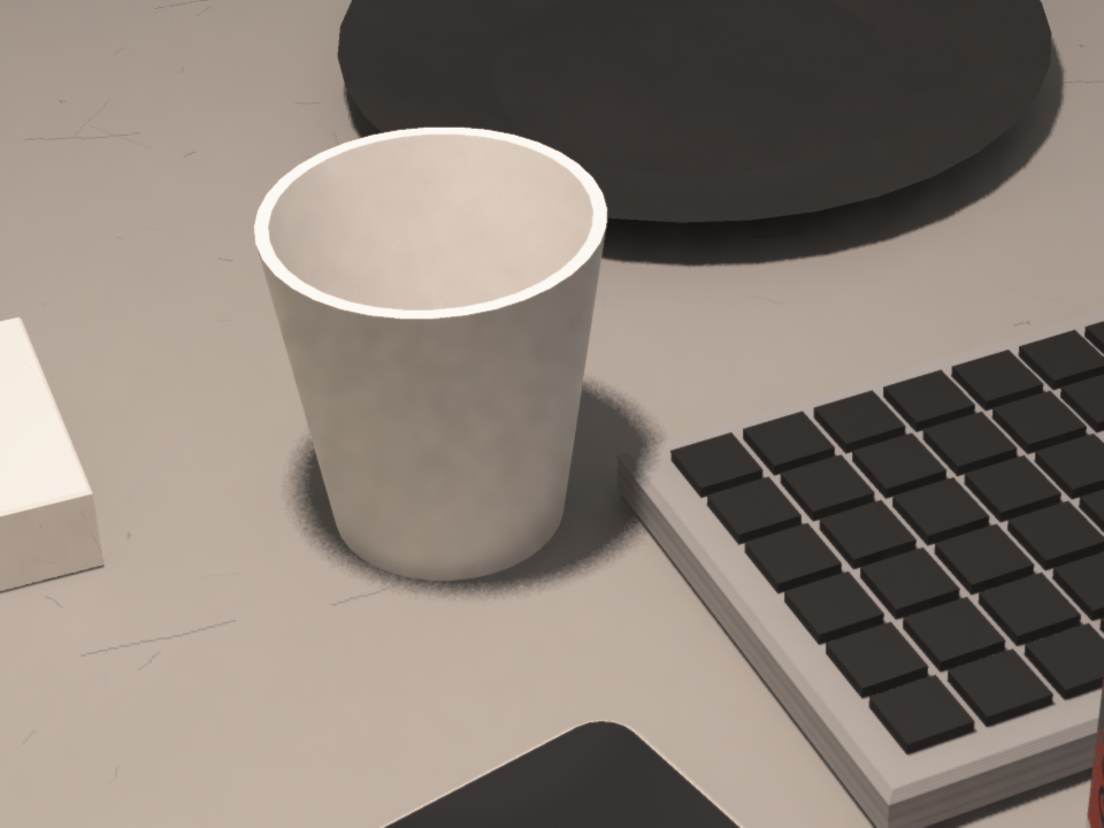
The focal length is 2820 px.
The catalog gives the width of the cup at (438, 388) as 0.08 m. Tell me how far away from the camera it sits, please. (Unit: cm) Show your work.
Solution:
Actual size = 8.0 cm (given)
Edges: (299, 392), (592, 308)
Apparent size = √((592 − 299)² + (392 − 308)²) = 305 px
Distance = focal length × actual size / apparent size = 2820 × 8.0 / 305 = 74.0 cm
